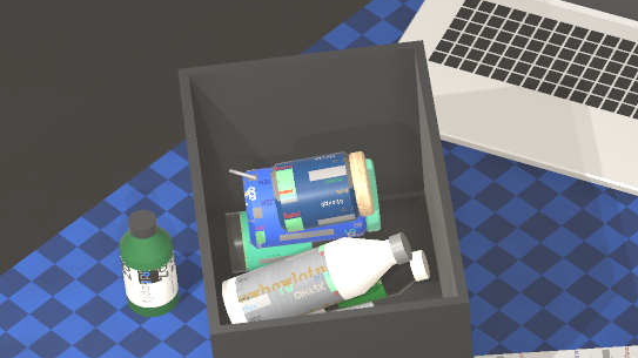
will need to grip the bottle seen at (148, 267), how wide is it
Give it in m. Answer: Approx. 0.06 m
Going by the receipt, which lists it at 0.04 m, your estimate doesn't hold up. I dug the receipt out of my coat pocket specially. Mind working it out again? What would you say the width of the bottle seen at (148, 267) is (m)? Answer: 0.04 m
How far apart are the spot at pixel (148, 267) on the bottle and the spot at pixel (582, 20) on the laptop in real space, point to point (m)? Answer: Approx. 0.45 m
